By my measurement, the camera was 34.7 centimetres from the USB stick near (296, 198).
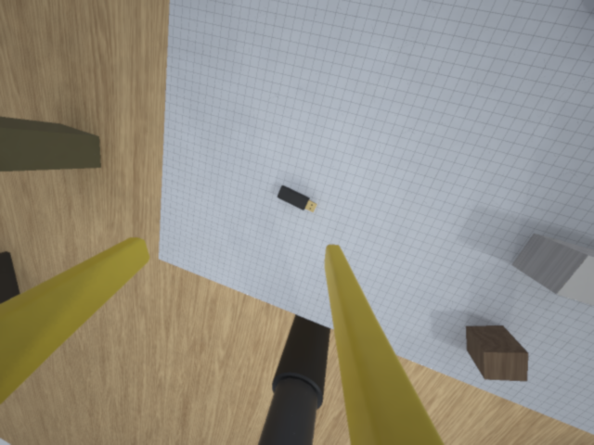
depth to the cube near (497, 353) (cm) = 30.4
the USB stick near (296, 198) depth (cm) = 34.7
